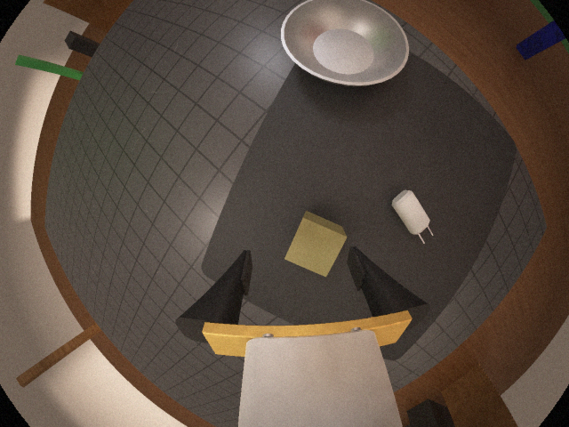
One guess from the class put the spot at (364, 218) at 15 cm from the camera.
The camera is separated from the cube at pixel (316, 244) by 17 cm.
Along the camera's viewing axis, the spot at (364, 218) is 20 cm out.
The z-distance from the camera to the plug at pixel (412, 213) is 17 cm.
